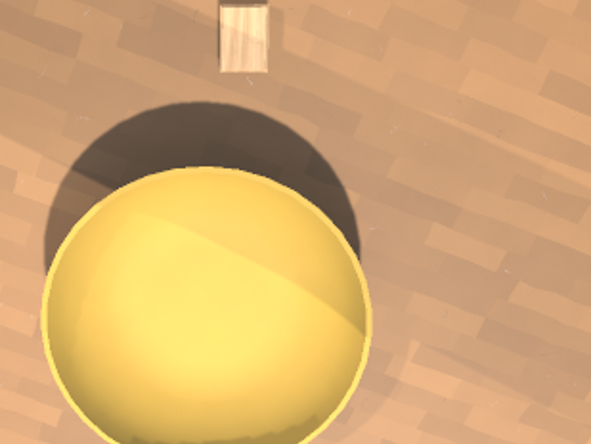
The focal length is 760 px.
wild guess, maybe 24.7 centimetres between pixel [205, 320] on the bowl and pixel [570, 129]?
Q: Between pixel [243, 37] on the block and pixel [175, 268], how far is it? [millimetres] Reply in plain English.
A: I'd say 131 mm.
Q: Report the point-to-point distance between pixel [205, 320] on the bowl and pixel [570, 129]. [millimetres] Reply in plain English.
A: Roughly 223 mm in a straight line.
